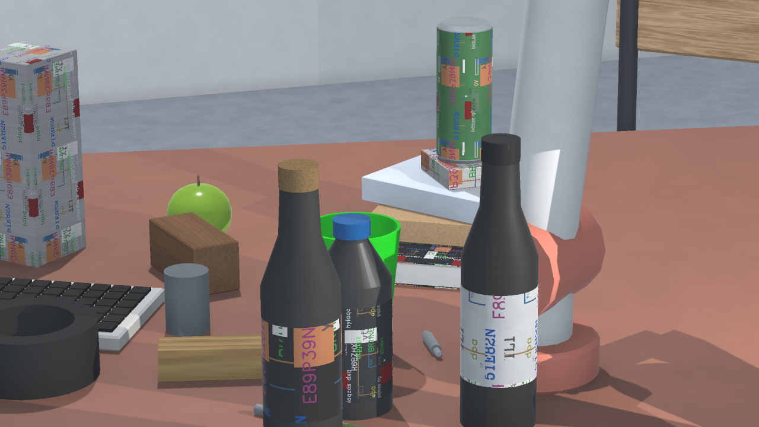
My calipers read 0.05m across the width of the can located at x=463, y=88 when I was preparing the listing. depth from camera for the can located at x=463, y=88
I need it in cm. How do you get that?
Actual size ≈ 5.0 cm, as given
Endpoints: (436, 90), (491, 90)
Size in pixels = 491 - 436 = 55 px
Focal length ≈ 2220 px
Distance = focal length × actual size / size in pixels = 2220 × 5.0 / 55 = 201.8 cm
